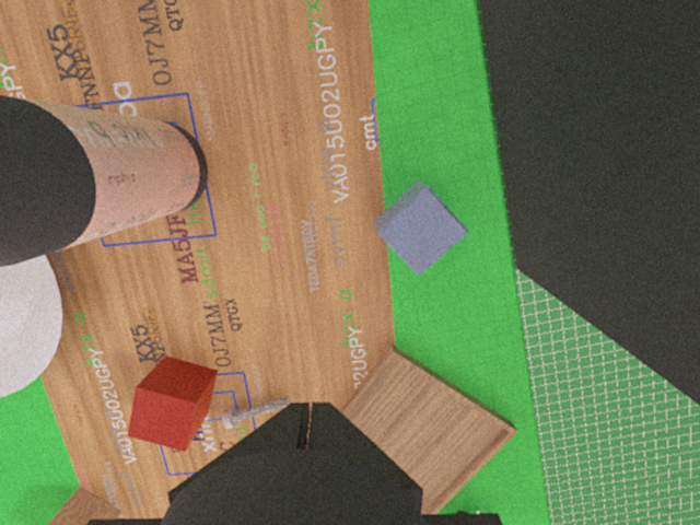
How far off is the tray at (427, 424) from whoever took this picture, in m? 0.309 m
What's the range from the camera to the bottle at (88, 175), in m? 0.147 m
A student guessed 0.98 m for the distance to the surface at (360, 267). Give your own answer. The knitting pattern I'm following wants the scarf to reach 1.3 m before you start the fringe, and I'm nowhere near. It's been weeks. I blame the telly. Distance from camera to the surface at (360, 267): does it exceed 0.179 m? yes
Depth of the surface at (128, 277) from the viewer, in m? 0.285 m
